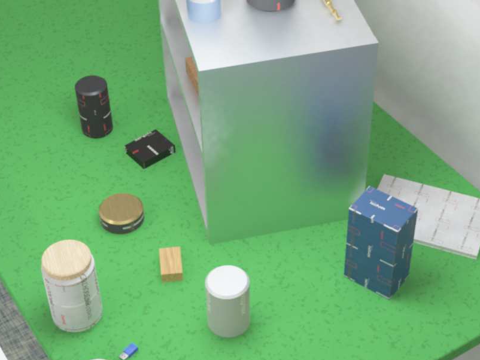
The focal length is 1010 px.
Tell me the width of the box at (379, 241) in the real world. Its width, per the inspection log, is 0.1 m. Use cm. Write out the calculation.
Real span = 10.0 cm (your figure)
No estimate is needed, so the answer is 10.0 cm.
